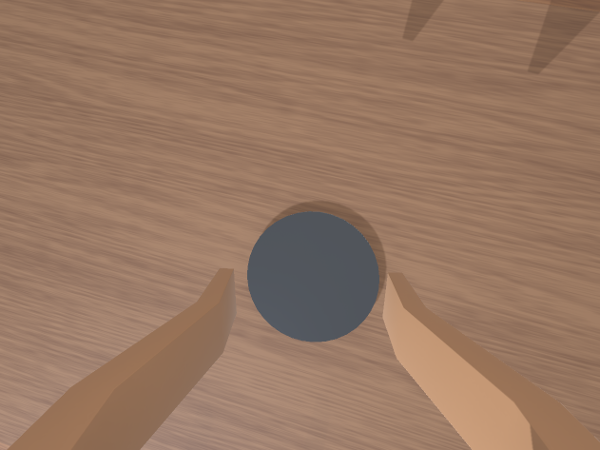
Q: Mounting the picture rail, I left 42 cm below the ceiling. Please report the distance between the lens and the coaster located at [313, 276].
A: around 21.9 cm
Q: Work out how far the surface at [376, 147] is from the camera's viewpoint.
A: around 20.9 cm
